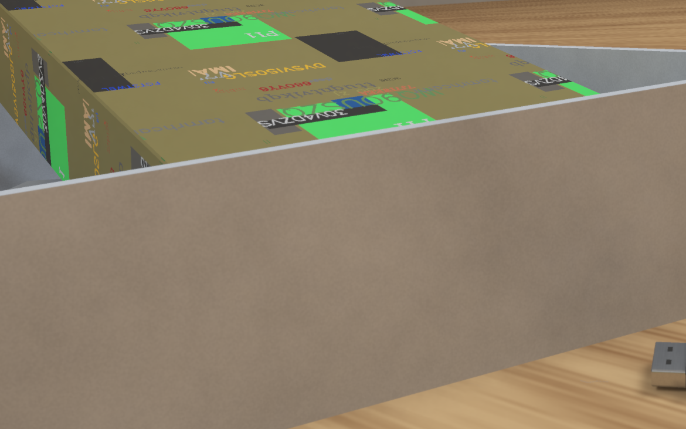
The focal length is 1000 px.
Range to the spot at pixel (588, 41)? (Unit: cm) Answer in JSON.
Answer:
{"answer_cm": 138.5}
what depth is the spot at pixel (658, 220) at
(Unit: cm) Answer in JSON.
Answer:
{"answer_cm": 30.6}
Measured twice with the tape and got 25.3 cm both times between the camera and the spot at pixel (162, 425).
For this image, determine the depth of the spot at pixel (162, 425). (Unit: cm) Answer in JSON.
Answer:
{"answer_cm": 25.3}
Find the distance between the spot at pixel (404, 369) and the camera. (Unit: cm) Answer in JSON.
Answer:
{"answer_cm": 27.9}
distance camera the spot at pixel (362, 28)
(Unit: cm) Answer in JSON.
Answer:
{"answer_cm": 46.8}
